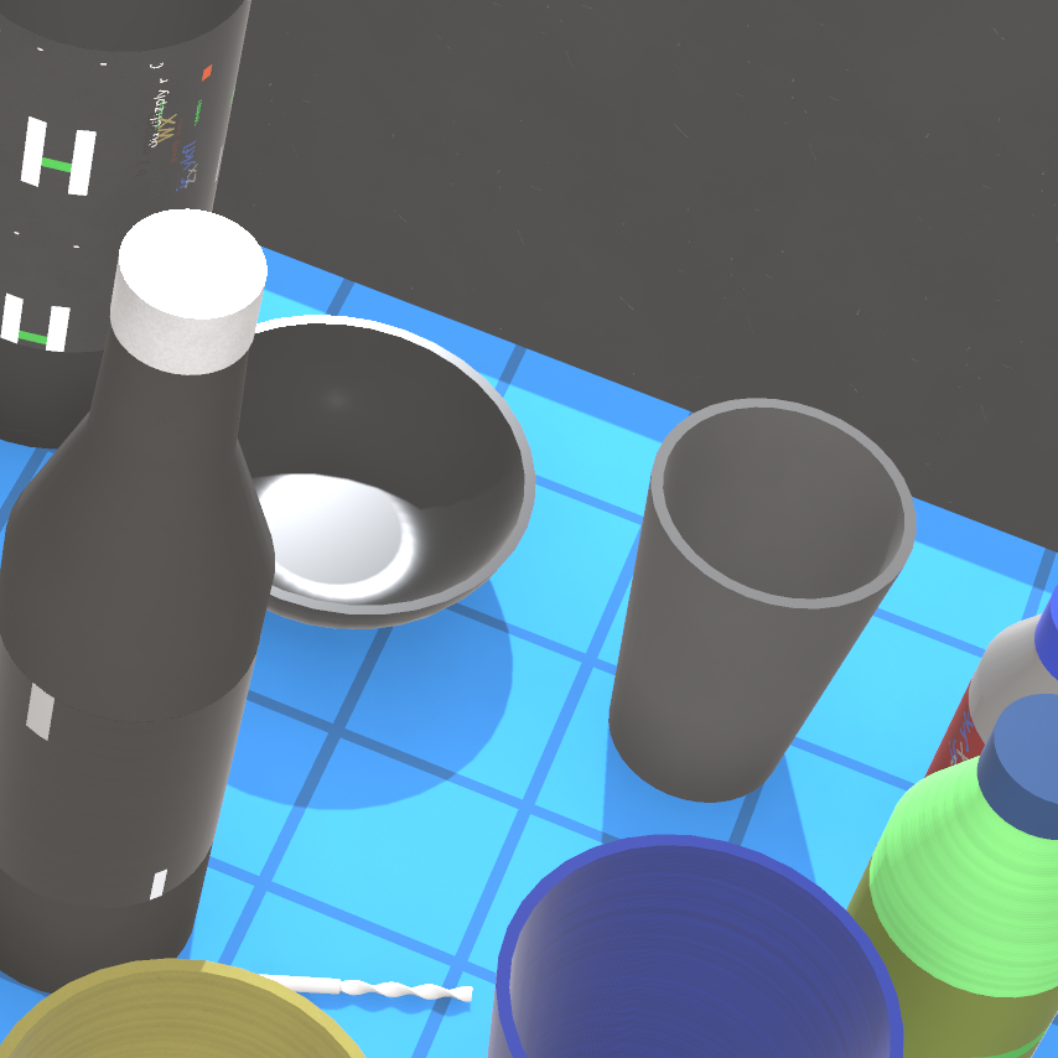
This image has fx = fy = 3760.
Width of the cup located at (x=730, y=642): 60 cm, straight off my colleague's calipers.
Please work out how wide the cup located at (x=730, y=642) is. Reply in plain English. Roughly 60 millimetres. The 60 cm figure must have the wrong number or unit.
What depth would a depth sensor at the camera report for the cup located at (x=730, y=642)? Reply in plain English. Depth: 914 millimetres.
